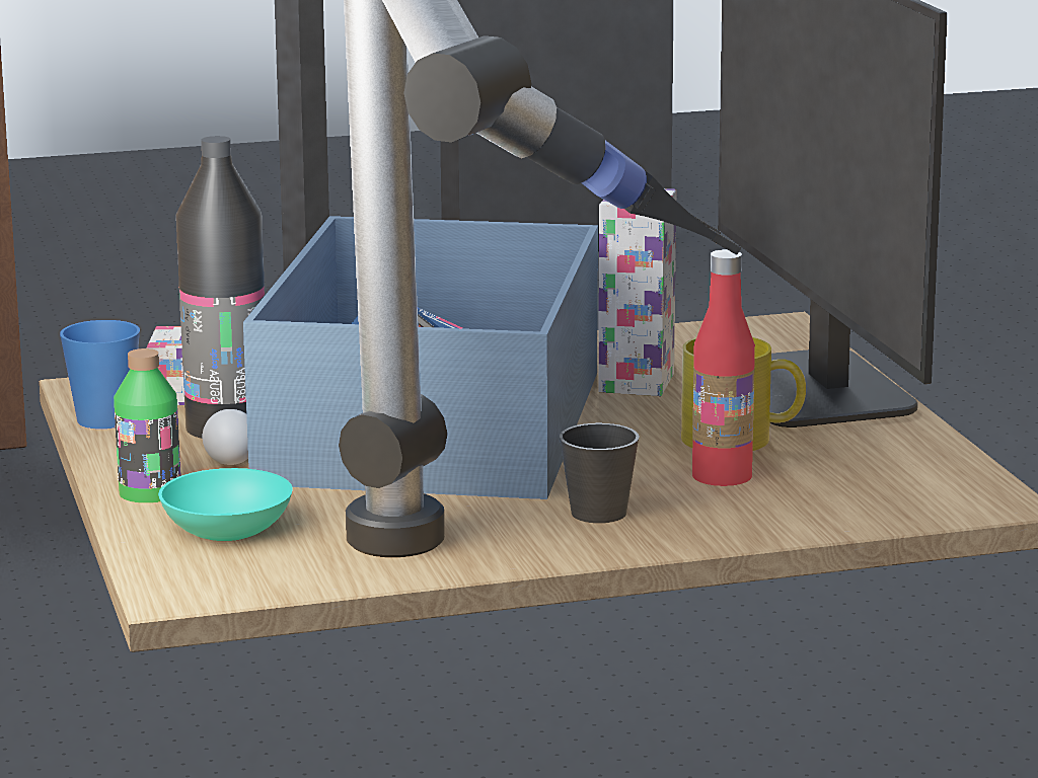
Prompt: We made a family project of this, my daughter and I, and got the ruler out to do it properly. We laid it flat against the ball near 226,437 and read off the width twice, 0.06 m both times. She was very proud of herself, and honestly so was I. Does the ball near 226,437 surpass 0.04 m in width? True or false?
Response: true

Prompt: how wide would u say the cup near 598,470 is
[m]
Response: 0.09

